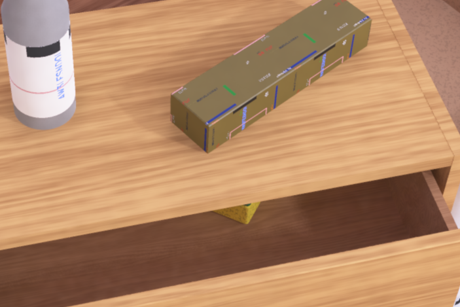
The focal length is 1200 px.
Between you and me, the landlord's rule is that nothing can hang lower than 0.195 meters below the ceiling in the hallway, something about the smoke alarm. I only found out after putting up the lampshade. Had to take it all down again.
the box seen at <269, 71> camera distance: 0.972 meters.
